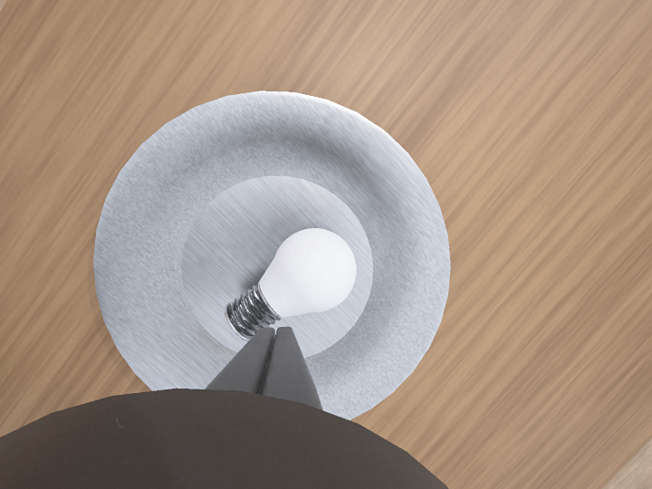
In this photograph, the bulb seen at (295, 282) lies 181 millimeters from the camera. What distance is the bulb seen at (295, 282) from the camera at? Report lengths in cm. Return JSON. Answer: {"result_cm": 18.1}
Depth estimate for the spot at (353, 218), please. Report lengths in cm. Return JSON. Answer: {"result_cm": 22.4}
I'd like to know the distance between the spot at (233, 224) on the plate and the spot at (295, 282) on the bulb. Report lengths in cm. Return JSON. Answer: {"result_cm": 6.7}
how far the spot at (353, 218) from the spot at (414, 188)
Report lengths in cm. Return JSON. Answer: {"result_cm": 4.2}
